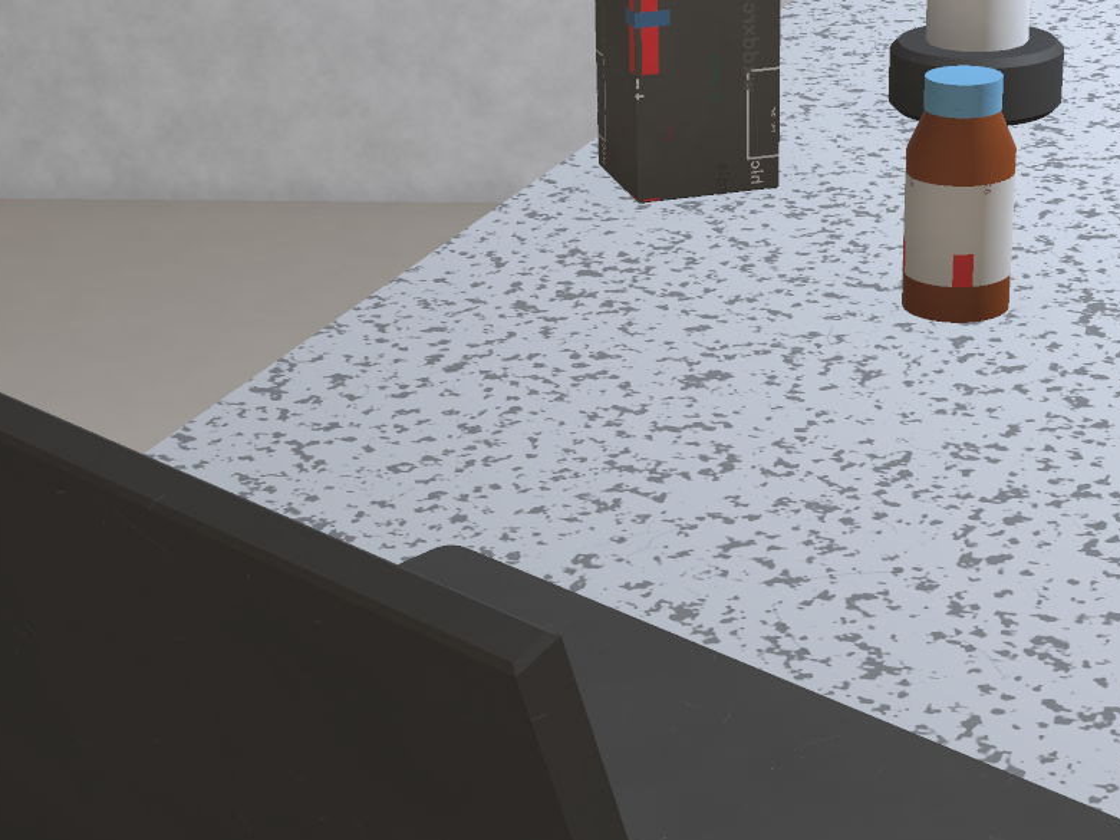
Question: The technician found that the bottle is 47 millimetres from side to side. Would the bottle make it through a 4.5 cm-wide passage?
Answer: No.

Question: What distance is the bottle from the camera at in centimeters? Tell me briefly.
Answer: Depth: 103.7 cm.

